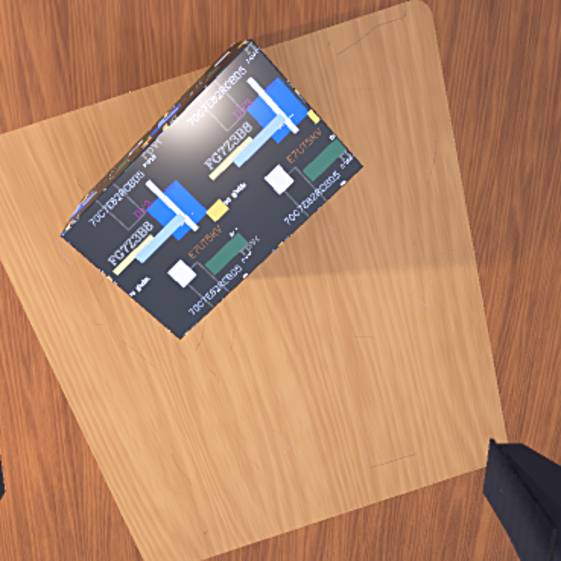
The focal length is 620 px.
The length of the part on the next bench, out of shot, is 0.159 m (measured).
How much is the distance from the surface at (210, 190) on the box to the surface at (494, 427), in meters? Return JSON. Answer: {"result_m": 0.281}
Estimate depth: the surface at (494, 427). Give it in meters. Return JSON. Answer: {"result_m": 0.433}
